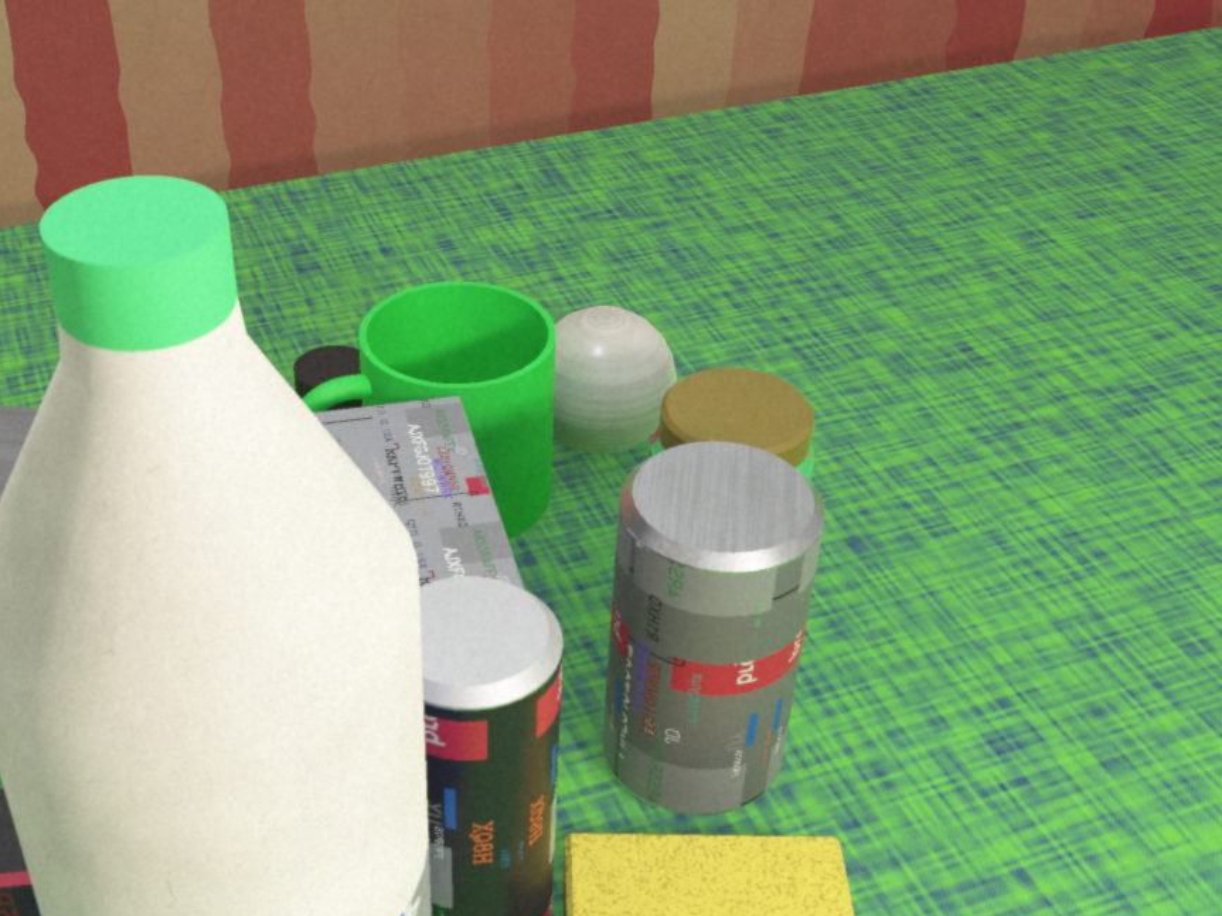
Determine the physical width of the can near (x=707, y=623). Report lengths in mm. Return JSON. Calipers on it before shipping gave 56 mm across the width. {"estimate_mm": 56}
